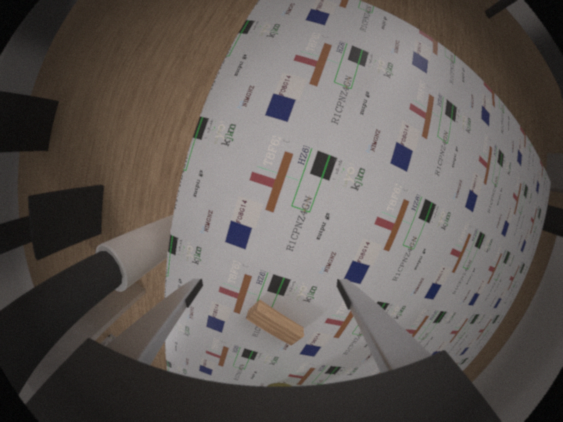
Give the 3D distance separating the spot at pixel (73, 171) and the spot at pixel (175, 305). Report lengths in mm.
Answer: About 2004 mm.
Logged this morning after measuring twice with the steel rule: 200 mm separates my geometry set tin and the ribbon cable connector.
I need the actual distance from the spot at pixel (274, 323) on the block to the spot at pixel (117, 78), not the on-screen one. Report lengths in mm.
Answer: About 1782 mm.
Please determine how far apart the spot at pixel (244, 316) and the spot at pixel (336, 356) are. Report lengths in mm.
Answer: About 180 mm.
